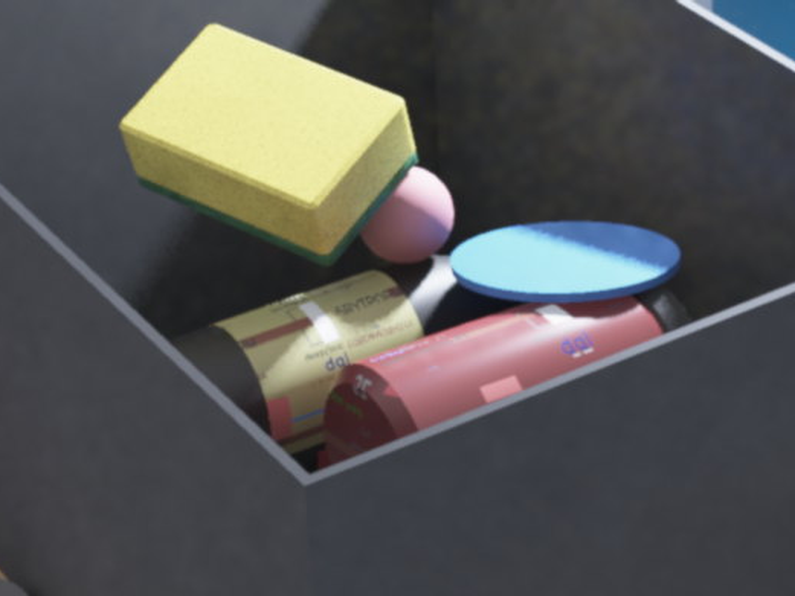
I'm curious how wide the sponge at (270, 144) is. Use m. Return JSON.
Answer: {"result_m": 0.073}
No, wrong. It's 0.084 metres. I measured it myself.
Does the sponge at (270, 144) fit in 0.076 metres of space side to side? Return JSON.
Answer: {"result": false}
